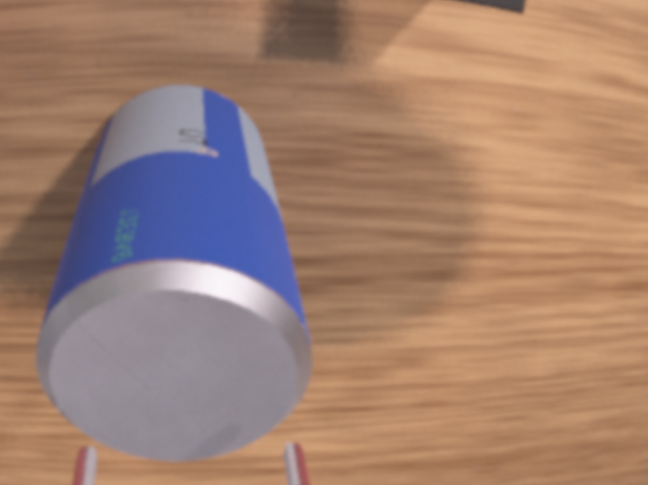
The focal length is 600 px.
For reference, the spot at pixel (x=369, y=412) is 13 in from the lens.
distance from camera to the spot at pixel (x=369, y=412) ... 13 in
